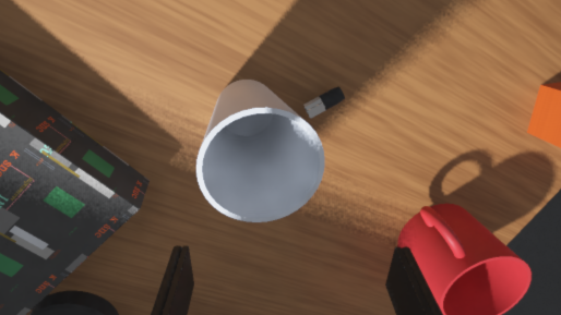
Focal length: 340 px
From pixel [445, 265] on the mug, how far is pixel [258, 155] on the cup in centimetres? My estimate is 20.3cm.
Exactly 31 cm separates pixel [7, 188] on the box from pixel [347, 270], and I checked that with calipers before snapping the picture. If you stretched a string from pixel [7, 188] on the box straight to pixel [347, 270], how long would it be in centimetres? The answer is 31cm.
